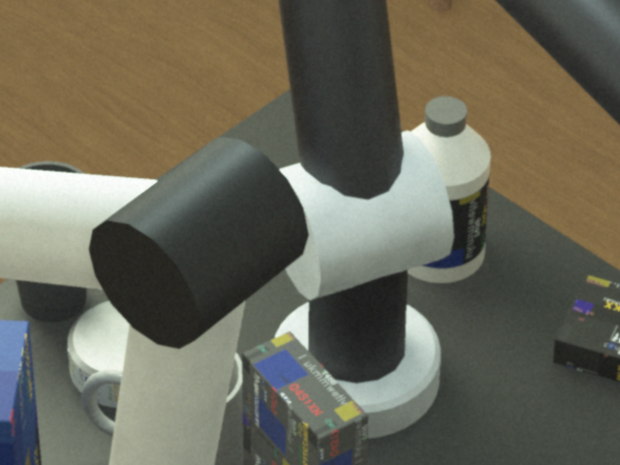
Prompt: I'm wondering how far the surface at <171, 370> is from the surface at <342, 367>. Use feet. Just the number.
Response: 2

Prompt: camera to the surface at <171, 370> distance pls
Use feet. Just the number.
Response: 5

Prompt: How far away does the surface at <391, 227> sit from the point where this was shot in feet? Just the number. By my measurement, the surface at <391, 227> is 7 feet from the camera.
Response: 7

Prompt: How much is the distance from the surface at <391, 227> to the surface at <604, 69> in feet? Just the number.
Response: 1

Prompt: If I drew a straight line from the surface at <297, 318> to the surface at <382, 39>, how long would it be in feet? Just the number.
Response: 1

